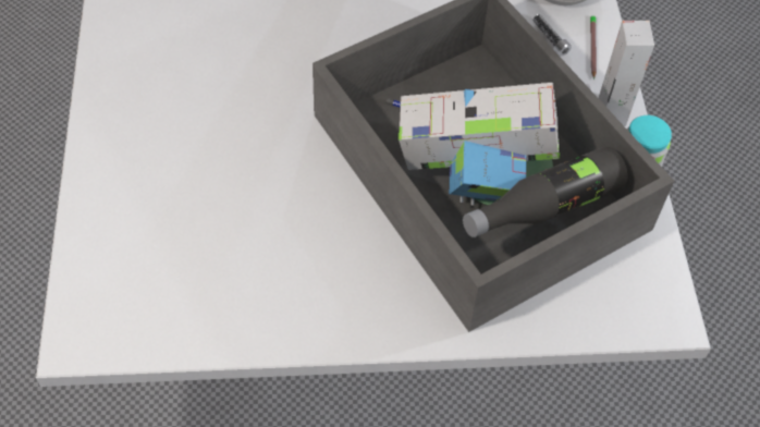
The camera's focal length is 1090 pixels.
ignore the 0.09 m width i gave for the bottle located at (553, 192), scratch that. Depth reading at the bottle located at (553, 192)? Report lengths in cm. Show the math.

Actual size: about 5.9 cm
Edges: (536, 173), (553, 217)
Size in pixels = sqrt((553 - 536)^2 + (217 - 173)^2) = 47 px
Depth = focal length * actual size / size in pixels = 1090 * 5.9 / 47 = 136.8 cm
